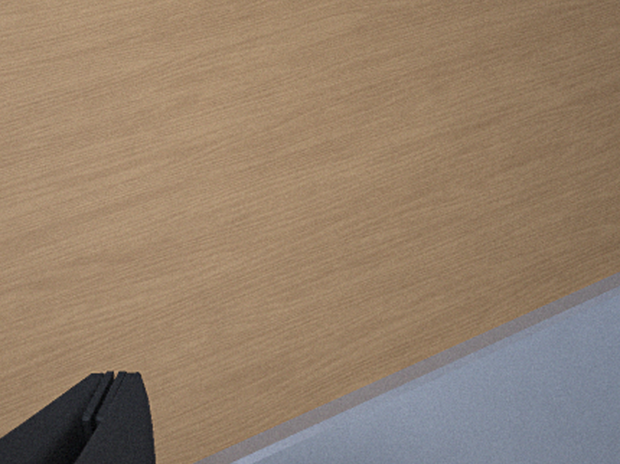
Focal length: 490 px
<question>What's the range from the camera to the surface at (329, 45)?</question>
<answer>The depth is 90.1 centimetres.</answer>
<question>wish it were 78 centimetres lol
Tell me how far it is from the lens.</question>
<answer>Around 90.1 centimetres.</answer>
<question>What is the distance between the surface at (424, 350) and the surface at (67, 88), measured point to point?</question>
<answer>About 72 centimetres.</answer>
